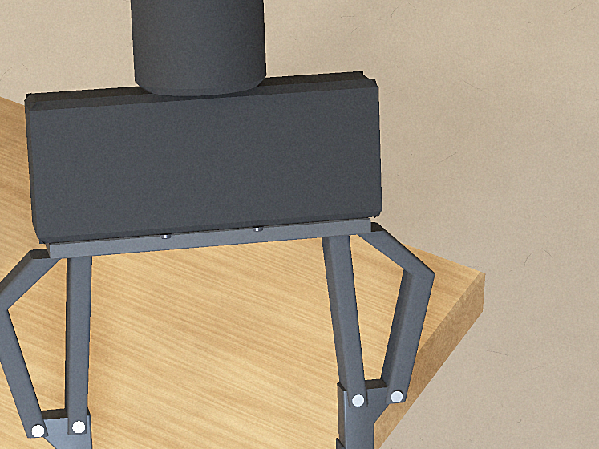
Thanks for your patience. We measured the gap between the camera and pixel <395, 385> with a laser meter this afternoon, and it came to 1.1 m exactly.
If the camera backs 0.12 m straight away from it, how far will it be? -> That would be 1.22 m.
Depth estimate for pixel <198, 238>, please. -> 1.058 m.
